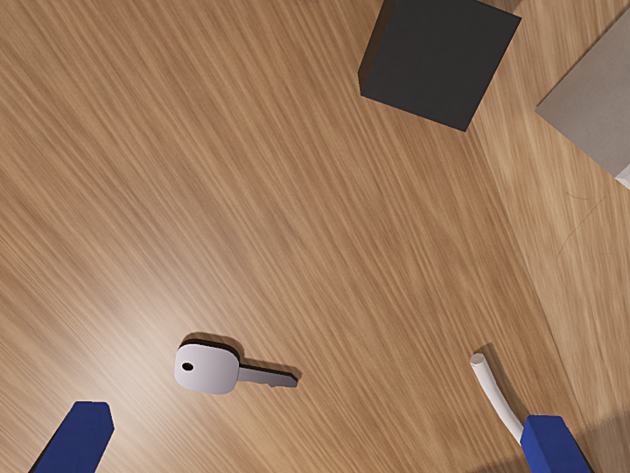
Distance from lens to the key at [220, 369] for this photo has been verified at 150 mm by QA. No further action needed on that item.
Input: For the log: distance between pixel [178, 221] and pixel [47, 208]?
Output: Approximately 33 mm.
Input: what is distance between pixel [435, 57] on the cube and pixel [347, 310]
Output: Approximately 74 mm.
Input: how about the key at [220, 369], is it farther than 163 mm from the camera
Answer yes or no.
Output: No.
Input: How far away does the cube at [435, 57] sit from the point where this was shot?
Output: Approximately 88 mm.
